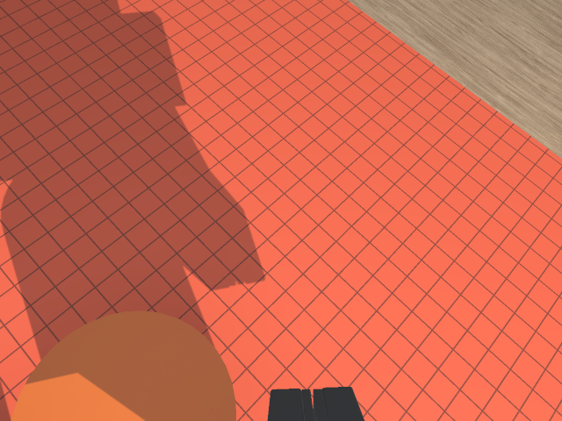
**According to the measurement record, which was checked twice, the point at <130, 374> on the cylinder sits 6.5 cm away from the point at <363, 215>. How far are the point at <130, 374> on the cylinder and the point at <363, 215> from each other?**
6.5 cm.

